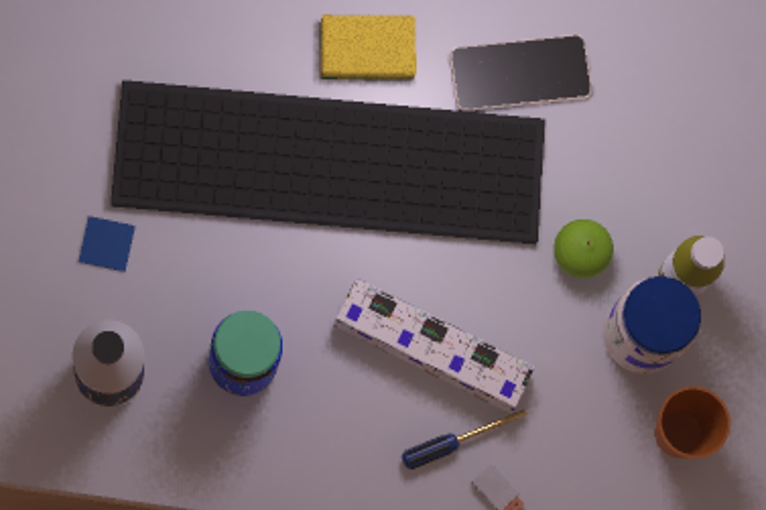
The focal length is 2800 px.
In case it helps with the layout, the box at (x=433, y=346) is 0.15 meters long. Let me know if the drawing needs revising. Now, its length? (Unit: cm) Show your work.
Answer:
Actual size = 15.0 cm, as given
No estimate is needed, so the answer is 15.0 cm.
